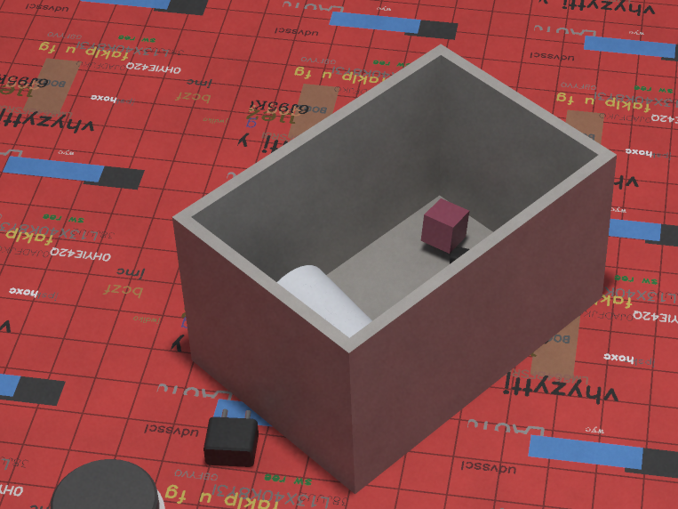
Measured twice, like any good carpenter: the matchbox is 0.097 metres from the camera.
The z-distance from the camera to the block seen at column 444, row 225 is 1.6 metres.
